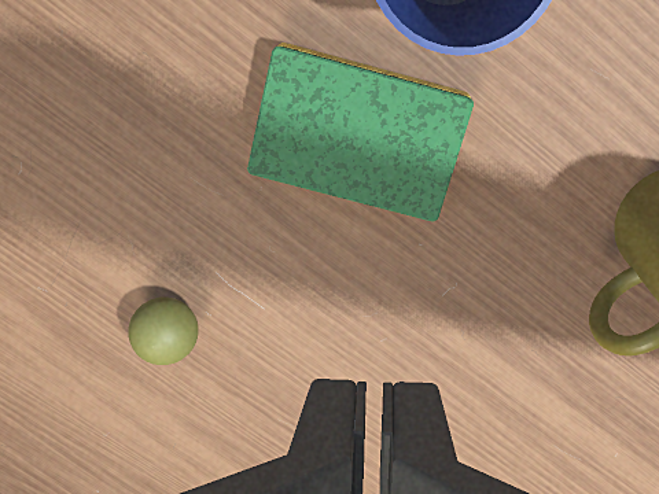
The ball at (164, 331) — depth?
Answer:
The range from the camera to the ball at (164, 331) is 42.3cm.
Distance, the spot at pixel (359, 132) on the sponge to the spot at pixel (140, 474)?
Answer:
The vector from the spot at pixel (359, 132) on the sponge to the spot at pixel (140, 474) has a length of 28cm.
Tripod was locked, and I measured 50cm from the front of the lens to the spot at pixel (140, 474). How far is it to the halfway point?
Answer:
It works out to 25cm.
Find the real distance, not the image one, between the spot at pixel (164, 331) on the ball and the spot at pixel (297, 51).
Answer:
The 3D distance between the spot at pixel (164, 331) on the ball and the spot at pixel (297, 51) comes to 17cm.
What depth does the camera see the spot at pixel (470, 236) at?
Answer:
The camera is separated from the spot at pixel (470, 236) by 42.4cm.
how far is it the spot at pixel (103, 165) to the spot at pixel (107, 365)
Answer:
The Euclidean distance from the spot at pixel (103, 165) to the spot at pixel (107, 365) measures 12.9cm.
